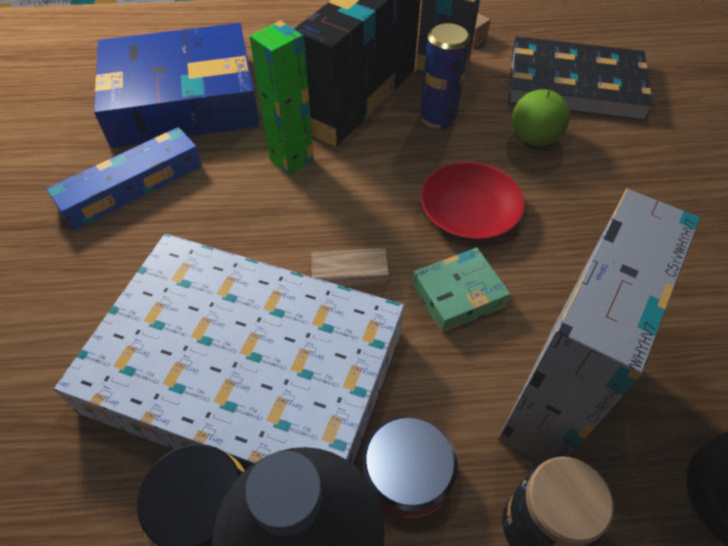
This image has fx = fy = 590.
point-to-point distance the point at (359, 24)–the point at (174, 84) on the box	0.265 m
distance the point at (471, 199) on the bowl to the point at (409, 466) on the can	0.362 m
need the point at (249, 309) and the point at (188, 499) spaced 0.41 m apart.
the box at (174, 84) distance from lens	0.787 m
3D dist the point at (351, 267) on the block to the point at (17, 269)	0.389 m
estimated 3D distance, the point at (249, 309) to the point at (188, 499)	0.201 m
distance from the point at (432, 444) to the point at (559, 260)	0.291 m
